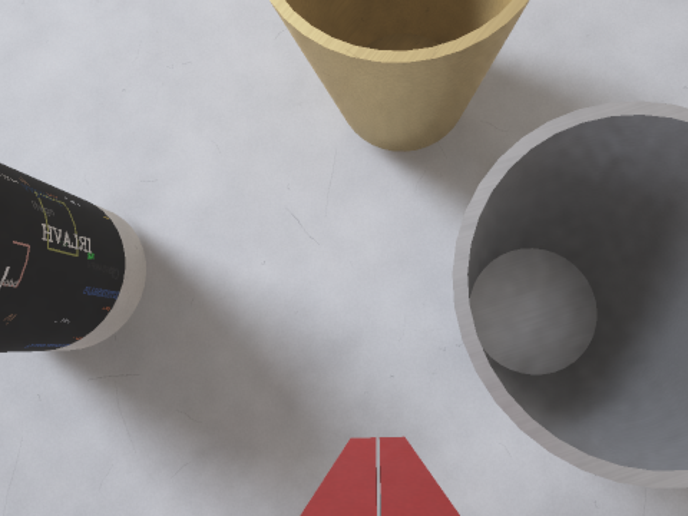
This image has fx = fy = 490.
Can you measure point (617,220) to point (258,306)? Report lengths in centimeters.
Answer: 13cm
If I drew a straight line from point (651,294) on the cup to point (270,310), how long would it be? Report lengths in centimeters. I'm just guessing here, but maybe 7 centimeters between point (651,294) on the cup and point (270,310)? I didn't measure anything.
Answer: 13.2cm
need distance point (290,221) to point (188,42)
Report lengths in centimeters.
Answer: 9.3cm
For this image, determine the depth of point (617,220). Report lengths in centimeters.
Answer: 14cm
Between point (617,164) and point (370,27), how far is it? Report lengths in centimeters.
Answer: 12cm
